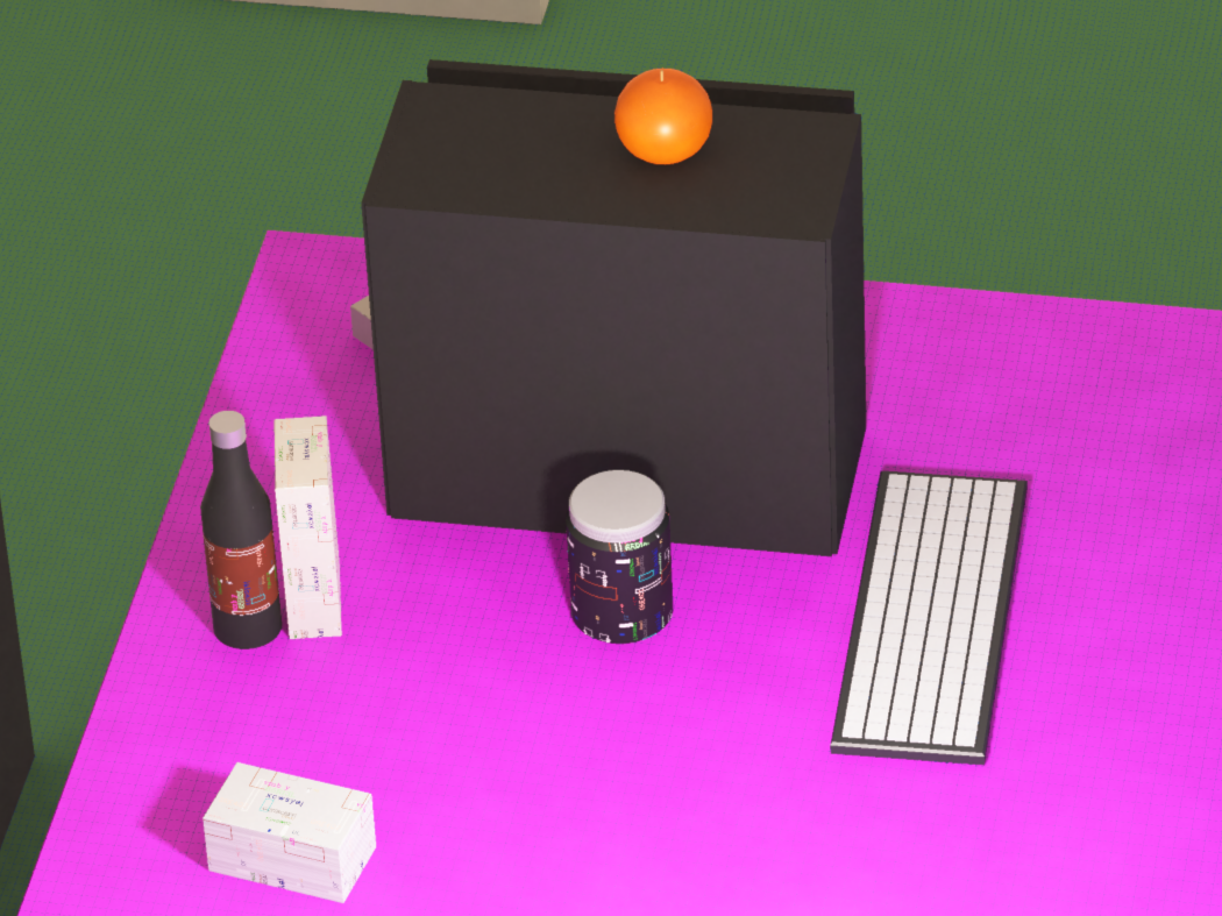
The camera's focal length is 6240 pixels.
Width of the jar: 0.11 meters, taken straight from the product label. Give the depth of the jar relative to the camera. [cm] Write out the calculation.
True span = 11.0 cm (given)
Edge pixels: (568, 559), (671, 554)
Span in the image = sqrt((671 - 568)**2 + (559 - 554)**2) = 103 px
Depth = focal length * true span / span in the image = 6240 * 11.0 / 103 = 666.4 cm
